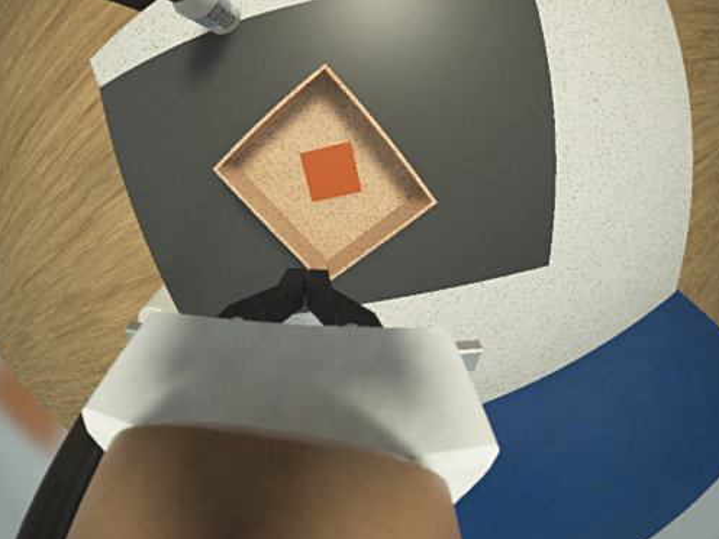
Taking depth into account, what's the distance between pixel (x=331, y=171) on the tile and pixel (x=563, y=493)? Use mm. Approximately 660 mm
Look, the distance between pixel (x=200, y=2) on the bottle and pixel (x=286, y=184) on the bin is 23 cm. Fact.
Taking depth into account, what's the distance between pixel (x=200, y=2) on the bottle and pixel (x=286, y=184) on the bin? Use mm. 230 mm
